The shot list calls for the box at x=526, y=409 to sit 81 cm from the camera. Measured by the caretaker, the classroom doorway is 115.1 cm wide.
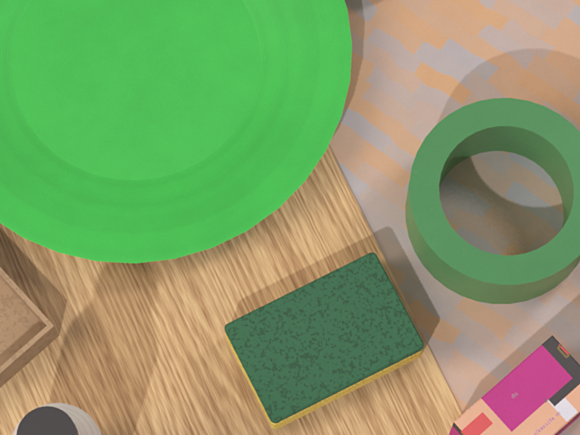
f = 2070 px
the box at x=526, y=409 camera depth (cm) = 113.3
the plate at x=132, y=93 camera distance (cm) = 122.4
